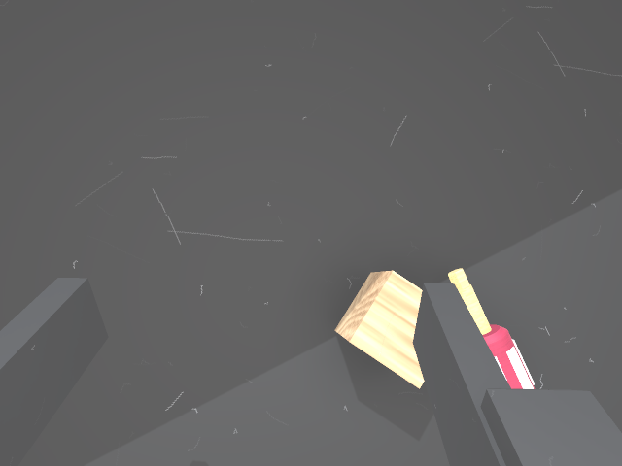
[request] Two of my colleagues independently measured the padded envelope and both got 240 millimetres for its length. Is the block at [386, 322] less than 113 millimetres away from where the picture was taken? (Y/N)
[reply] N
